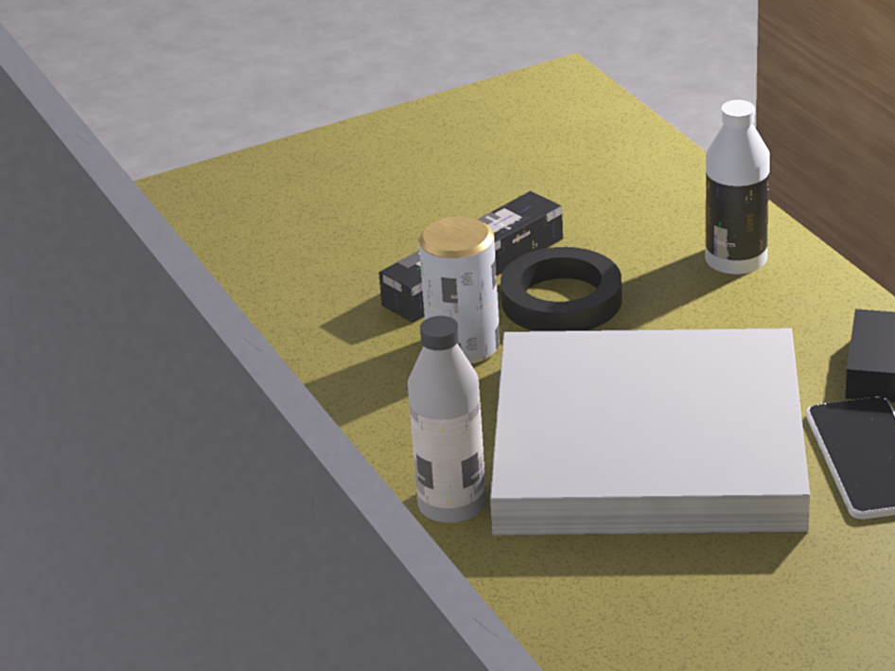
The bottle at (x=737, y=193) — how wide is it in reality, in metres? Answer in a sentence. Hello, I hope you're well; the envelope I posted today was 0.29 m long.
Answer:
Measured across, the bottle at (x=737, y=193) comes to 0.06 m.
